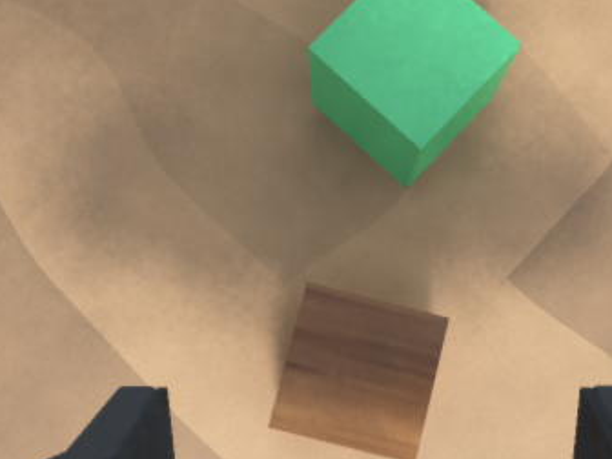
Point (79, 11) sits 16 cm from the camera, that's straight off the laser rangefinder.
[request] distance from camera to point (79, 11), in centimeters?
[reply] 16 cm.
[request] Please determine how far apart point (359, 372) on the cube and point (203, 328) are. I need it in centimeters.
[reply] About 3.9 cm.
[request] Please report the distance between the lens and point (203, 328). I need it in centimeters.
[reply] About 14.6 cm.
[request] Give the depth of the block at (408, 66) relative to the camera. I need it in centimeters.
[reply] About 12.8 cm.
